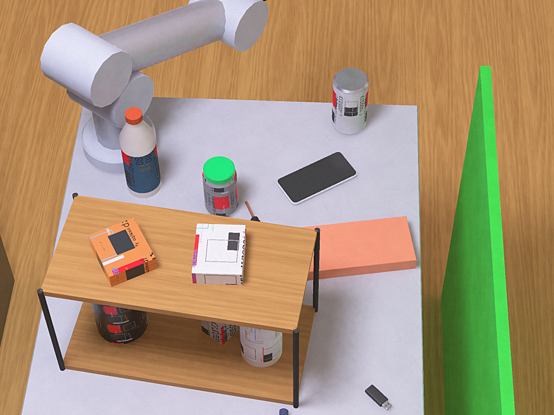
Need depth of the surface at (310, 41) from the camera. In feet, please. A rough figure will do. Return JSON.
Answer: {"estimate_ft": 11}
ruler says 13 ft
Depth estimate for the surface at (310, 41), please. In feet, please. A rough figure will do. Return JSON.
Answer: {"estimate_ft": 13}
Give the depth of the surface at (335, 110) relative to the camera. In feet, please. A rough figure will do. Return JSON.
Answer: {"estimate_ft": 9}
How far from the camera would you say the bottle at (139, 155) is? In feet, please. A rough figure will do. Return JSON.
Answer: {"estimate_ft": 8}
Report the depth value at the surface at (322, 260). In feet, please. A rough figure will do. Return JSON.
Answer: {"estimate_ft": 8}
